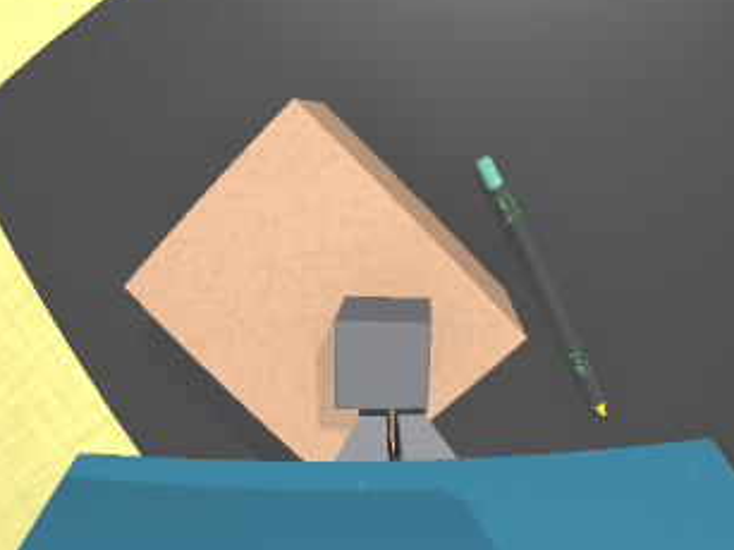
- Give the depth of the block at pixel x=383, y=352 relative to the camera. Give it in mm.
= 196
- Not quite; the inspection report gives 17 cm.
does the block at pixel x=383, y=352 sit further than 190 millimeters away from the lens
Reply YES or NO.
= NO
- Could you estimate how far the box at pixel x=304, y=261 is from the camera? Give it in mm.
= 193
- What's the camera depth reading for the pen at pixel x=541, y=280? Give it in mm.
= 241
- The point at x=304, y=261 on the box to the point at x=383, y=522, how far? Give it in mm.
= 130
